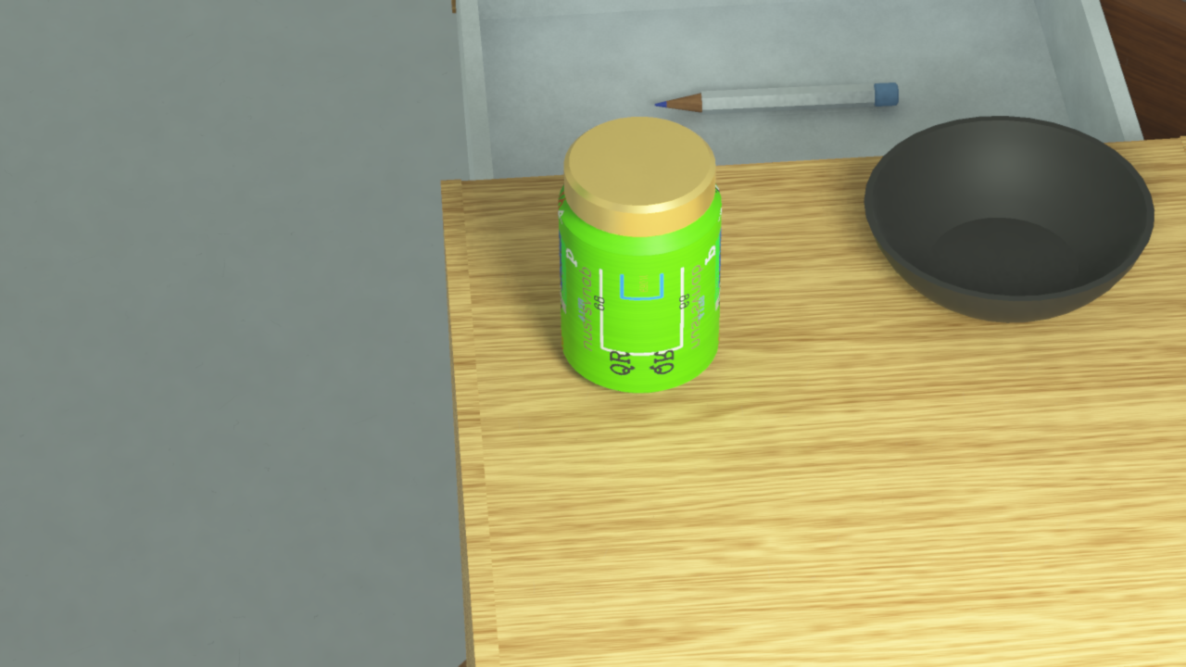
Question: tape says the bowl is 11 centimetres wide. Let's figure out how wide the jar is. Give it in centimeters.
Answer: 6 centimetres wide.

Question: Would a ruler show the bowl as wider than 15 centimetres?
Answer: No

